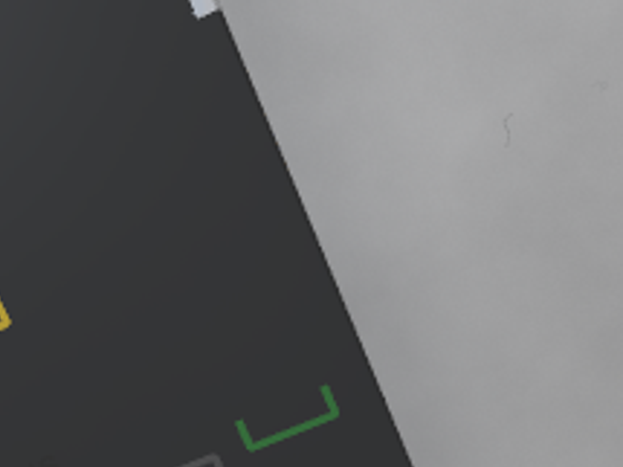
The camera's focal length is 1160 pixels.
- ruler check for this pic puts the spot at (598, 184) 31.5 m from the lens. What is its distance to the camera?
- 31.5 m can't be right. It looks like about 31.5 cm.
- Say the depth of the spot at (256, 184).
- 25.8 cm
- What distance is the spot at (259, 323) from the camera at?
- 26.4 cm
